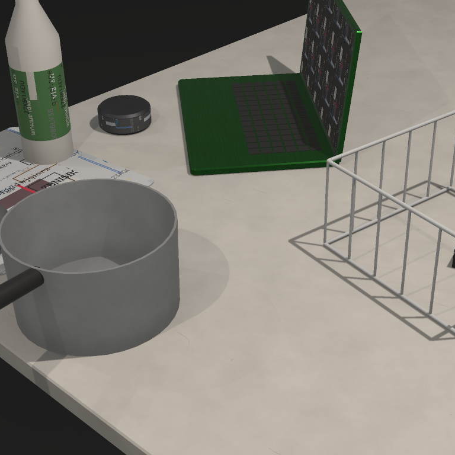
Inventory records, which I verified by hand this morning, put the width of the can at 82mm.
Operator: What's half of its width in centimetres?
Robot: Going by the figure you gave, it's 4.1cm.
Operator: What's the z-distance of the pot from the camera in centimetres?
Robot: Along the camera's viewing axis, the pot is 116.5cm out.
